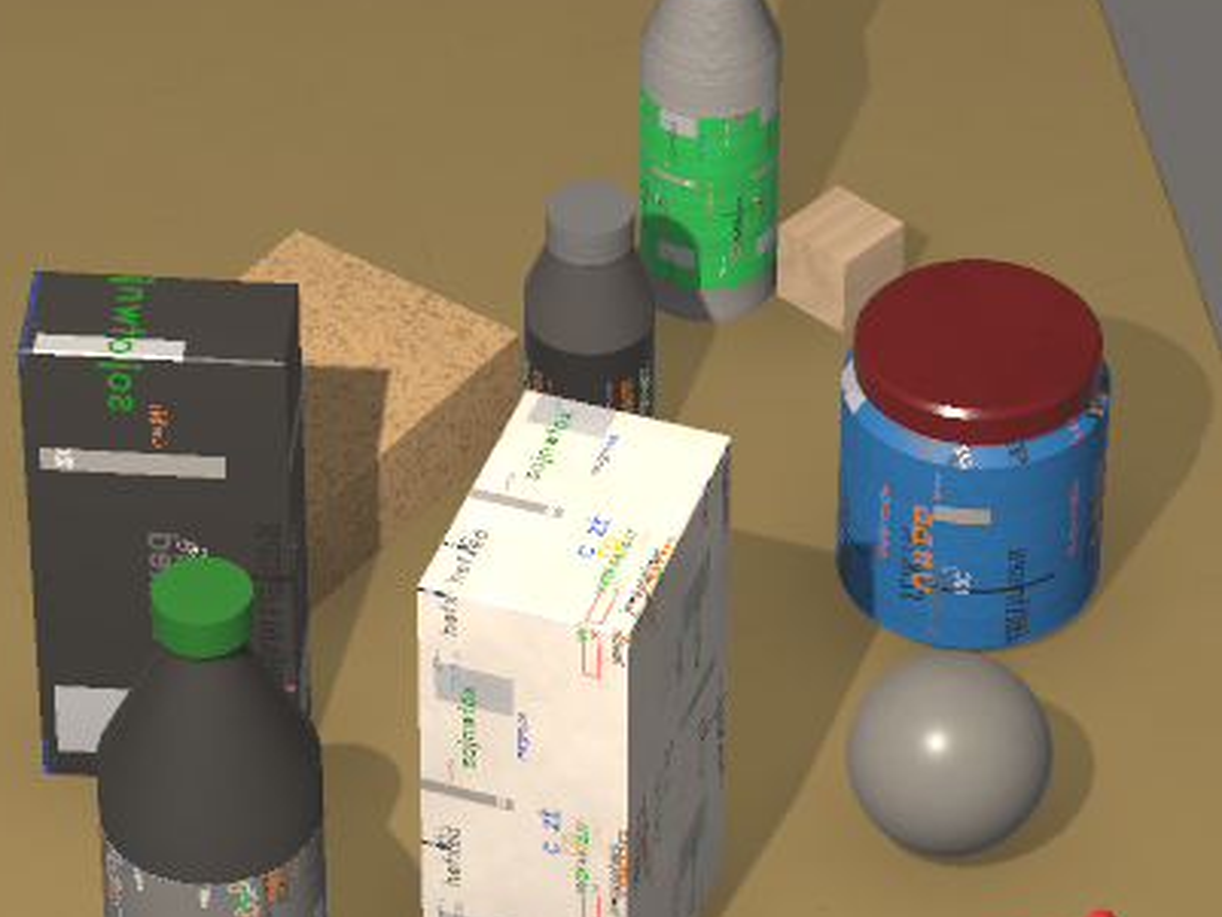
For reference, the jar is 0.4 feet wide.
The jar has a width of 0.4 feet.
